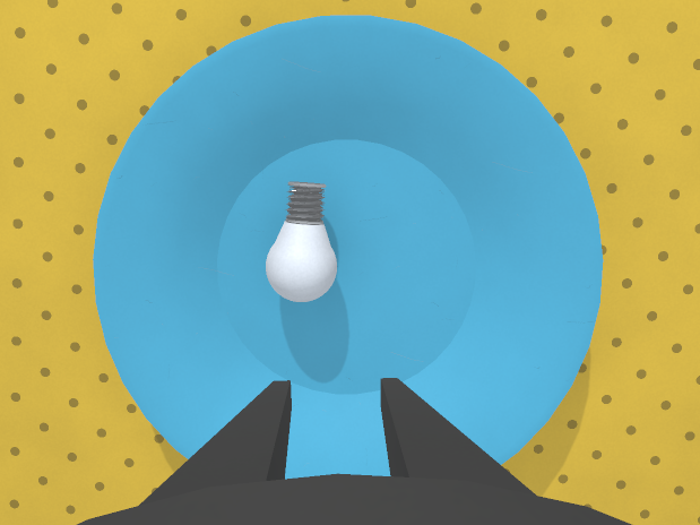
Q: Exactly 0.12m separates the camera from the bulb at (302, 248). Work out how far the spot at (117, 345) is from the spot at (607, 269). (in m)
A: 0.12m
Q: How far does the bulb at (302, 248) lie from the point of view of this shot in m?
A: 0.12m
